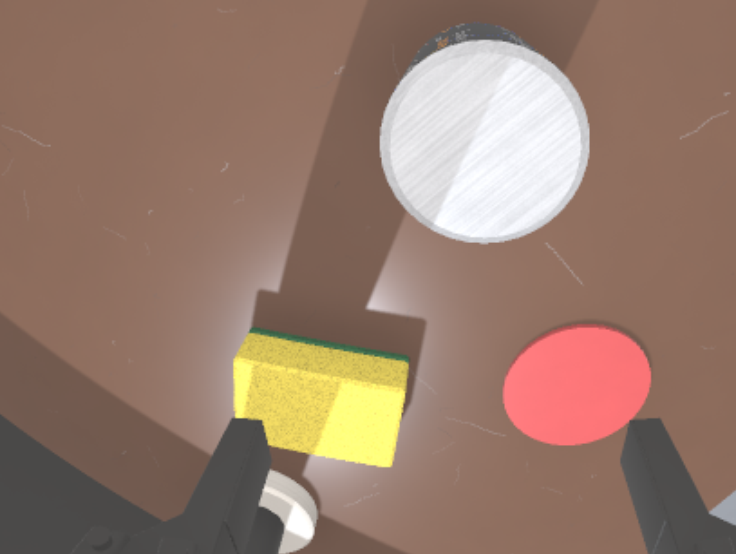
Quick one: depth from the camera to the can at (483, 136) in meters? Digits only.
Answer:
0.195
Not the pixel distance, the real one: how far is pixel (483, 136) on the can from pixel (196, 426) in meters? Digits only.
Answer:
0.33
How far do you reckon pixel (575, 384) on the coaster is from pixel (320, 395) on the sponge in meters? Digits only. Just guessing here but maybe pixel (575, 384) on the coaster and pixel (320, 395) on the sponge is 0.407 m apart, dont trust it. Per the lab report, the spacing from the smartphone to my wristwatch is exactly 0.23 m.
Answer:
0.161
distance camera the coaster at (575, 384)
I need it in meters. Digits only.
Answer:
0.364
